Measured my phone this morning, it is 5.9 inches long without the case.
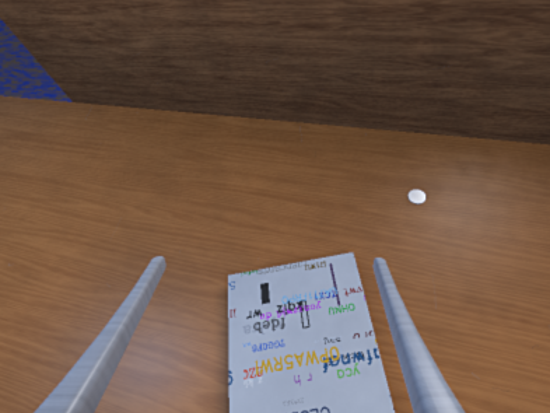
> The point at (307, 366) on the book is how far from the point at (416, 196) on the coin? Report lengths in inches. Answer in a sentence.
I get 9 inches.
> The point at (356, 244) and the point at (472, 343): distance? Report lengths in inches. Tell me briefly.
Roughly 5.7 inches in a straight line.
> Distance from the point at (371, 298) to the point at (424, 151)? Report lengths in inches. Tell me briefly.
Straight line: 8.6 inches.
